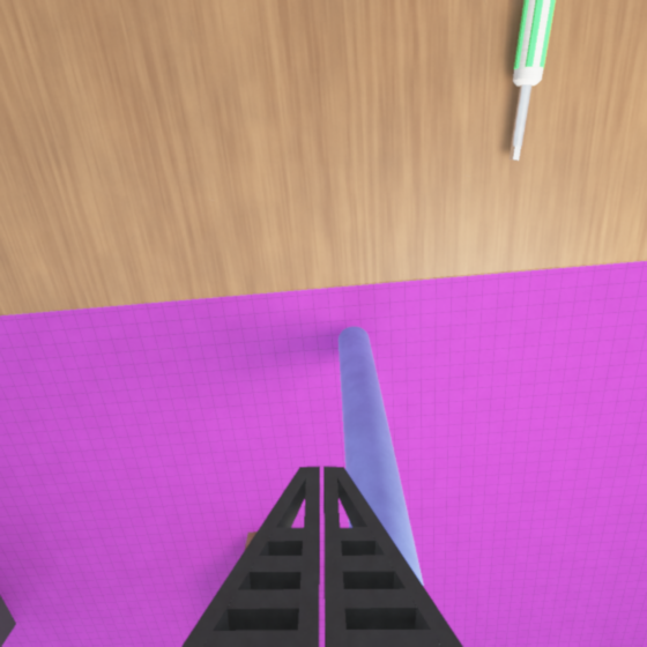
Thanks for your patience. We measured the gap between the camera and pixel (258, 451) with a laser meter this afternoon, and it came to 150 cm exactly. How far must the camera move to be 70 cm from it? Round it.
80 cm
